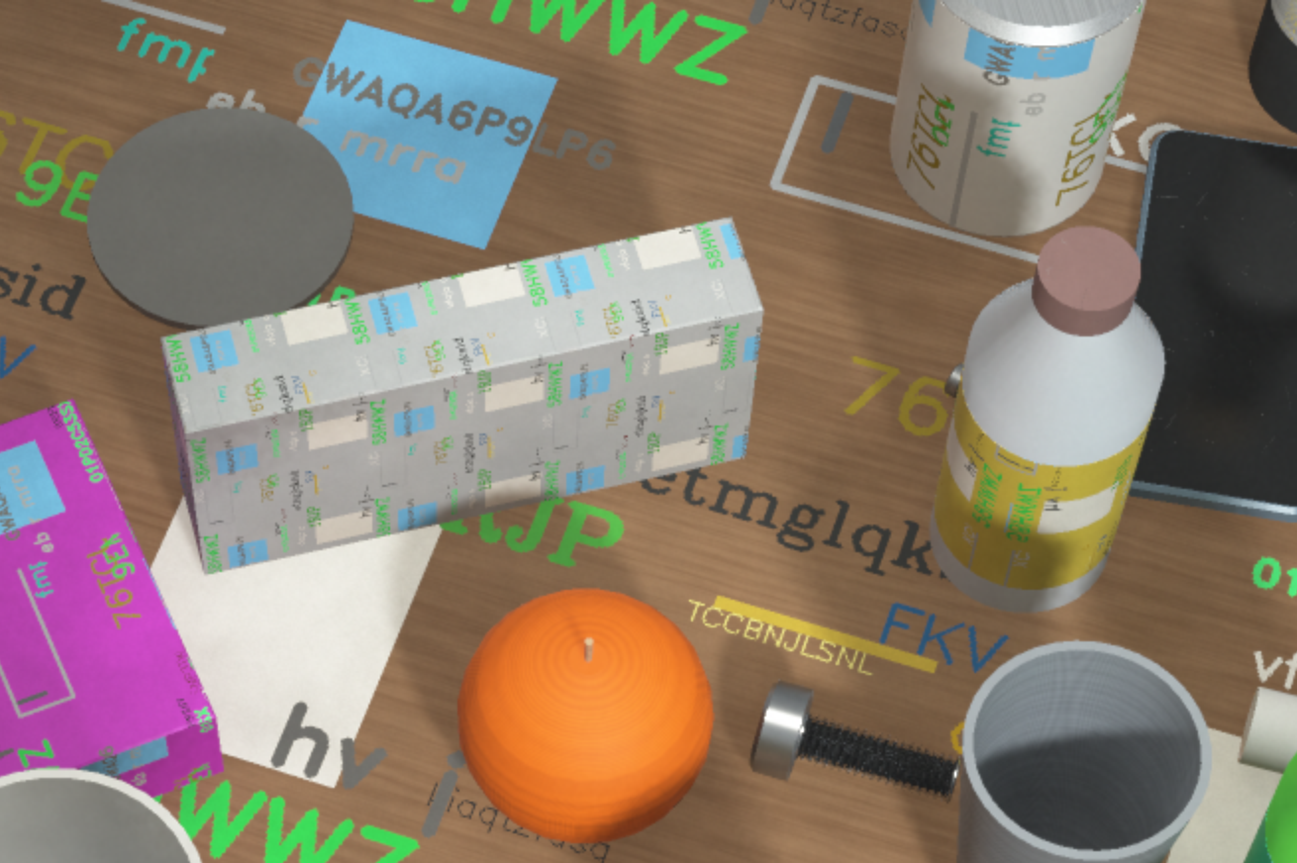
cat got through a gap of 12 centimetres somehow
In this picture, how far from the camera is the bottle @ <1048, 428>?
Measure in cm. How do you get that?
Physical size ≈ 5.8 cm
Opposite edges: (959, 392), (1142, 446)
Size in pixels = √((1142 - 959)² + (446 - 392)²) = 191 px
Focal length ≈ 3560 px
Depth = focal length · physical size / size in pixels = 3560 · 5.8 / 191 = 108.1 cm
